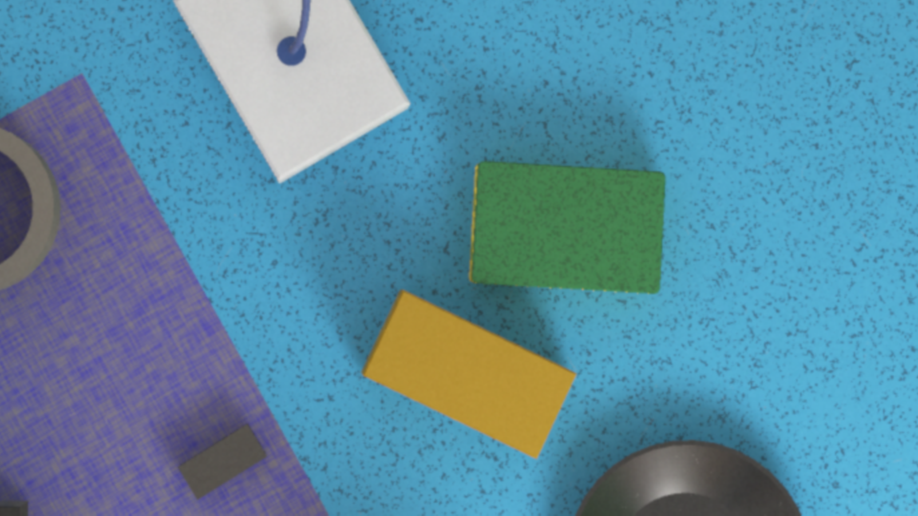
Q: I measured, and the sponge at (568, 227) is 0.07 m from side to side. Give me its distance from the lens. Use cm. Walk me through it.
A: Real size = 7.0 cm (given)
Opposite edges: (564, 288), (571, 165)
Apparent size = sqrt((571 - 564)**2 + (288 - 165)**2) = 123 px
Focal length ~ 2970 px
Distance = focal length * real size / apparent size = 2970 * 7.0 / 123 = 169.0 cm
